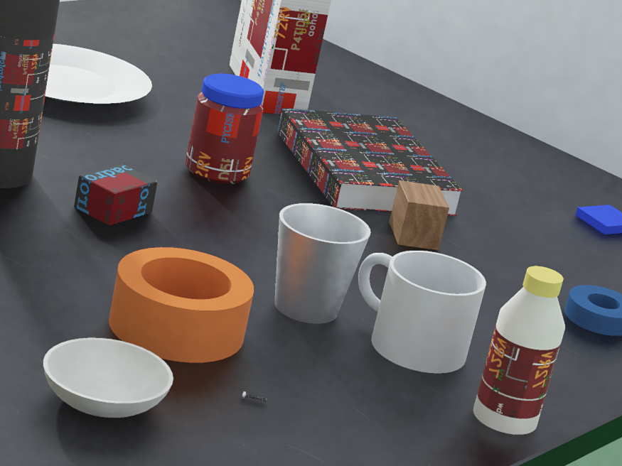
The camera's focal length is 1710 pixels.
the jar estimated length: 0.11 m.
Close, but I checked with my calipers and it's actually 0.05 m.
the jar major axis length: 0.05 m.
